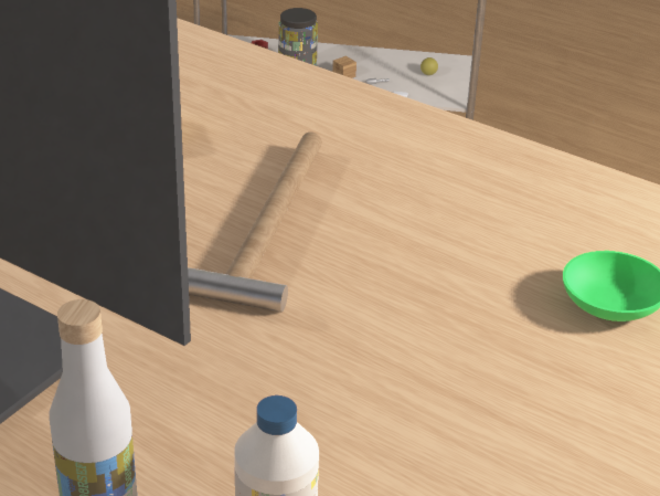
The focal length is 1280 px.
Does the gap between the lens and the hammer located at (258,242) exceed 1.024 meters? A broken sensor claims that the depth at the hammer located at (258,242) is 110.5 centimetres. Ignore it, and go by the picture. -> Yes
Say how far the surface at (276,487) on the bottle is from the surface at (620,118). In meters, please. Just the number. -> 2.575
